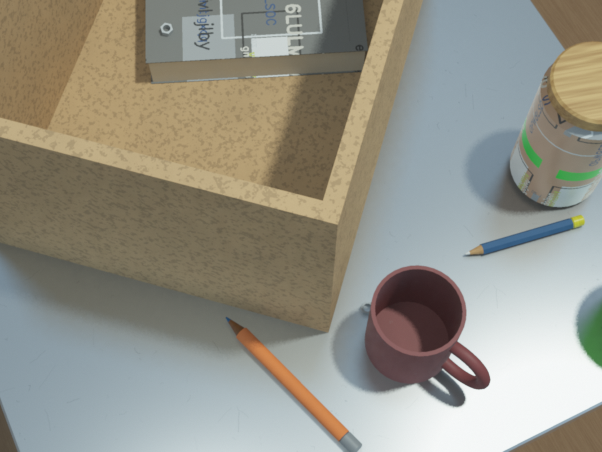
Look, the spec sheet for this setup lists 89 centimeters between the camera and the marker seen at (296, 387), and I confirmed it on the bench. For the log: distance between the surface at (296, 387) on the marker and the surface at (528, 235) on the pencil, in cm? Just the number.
26.6
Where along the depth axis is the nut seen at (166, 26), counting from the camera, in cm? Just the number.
100.1
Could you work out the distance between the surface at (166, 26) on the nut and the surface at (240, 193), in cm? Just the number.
36.1
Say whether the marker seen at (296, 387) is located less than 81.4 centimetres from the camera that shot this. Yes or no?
No
